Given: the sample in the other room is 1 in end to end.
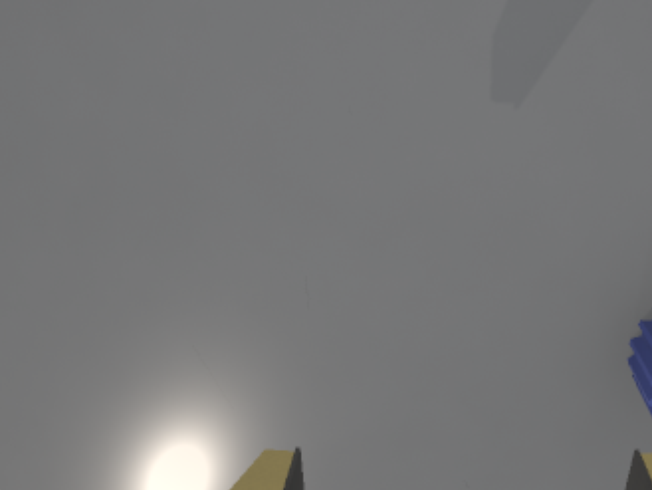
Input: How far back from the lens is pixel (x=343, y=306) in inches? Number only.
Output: 7.3
